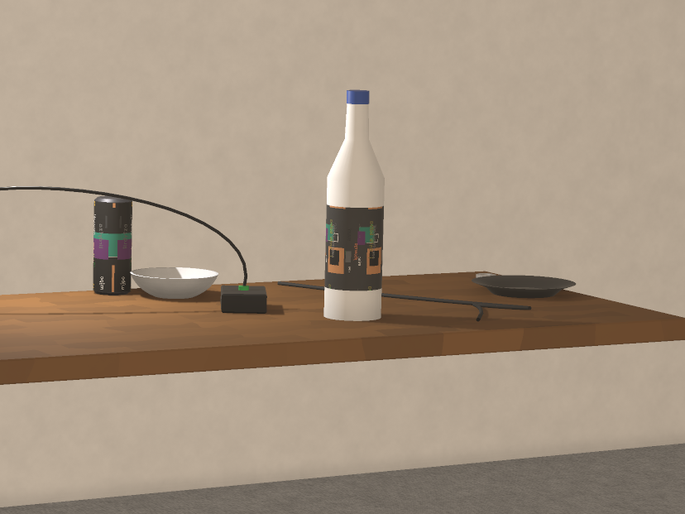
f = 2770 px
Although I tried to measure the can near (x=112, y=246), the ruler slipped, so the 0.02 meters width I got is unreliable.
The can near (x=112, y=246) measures 0.05 meters across.
